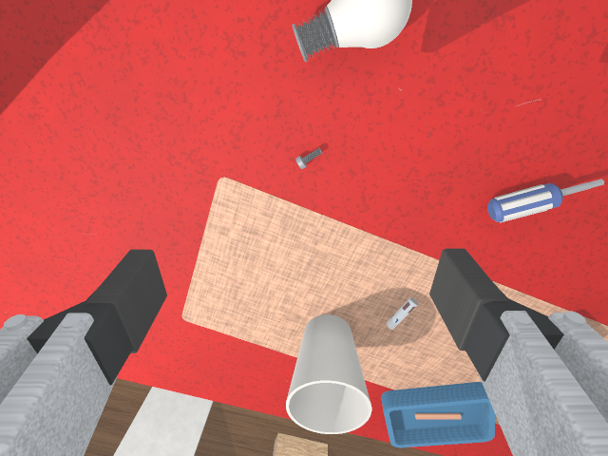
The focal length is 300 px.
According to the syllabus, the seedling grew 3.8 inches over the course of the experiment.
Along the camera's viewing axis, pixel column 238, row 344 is 15.2 inches out.
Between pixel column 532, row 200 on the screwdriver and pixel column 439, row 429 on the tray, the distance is 14 inches.
